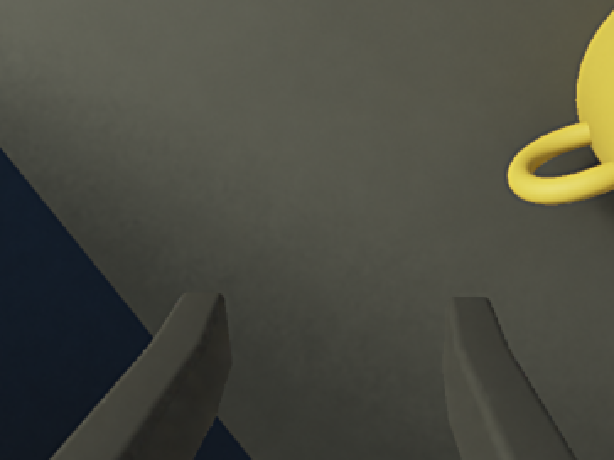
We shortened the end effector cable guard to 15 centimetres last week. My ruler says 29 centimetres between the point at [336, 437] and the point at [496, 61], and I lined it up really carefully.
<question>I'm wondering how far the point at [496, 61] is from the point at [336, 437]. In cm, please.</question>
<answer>It comes to 29 centimeters.</answer>
